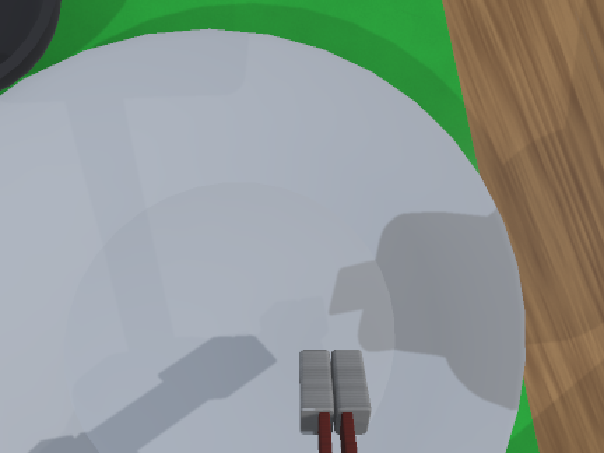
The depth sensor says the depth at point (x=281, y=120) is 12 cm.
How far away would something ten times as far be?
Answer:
120 cm
